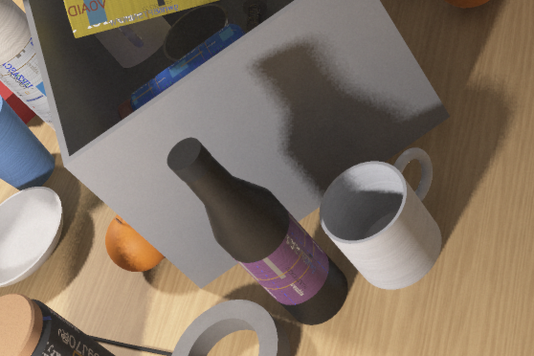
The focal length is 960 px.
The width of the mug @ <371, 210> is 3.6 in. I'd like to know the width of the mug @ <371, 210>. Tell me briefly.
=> Using the given value, 3.6 in.
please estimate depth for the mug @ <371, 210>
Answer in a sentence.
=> That's 34.8 in.
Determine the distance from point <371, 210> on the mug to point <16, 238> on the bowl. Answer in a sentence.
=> I get 18.5 in.
